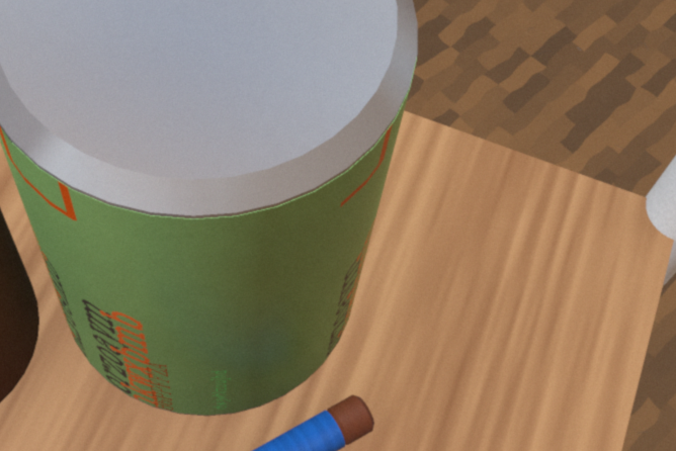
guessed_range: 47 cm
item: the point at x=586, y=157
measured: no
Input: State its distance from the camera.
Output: 66.4 cm
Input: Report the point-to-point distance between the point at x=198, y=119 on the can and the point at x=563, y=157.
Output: 52.9 cm
